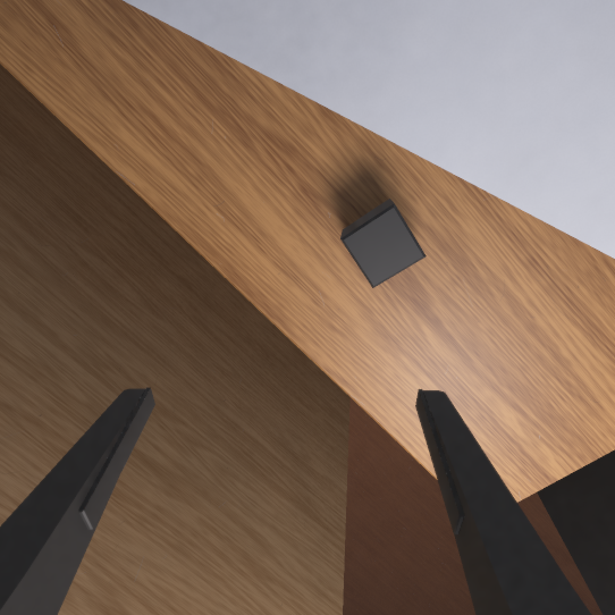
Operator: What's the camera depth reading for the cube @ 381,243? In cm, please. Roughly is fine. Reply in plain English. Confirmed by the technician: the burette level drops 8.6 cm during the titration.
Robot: Close to 19 cm.
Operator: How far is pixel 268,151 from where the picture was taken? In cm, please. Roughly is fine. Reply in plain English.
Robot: Approximately 22 cm.
